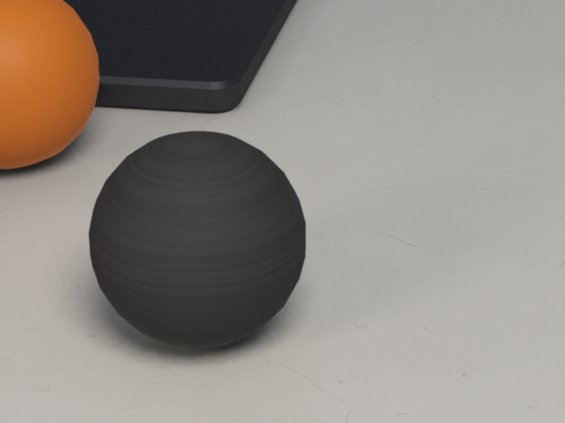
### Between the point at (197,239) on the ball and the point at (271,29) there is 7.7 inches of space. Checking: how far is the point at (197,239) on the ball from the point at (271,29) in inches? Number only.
7.7

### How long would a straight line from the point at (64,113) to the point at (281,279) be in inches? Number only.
4.2

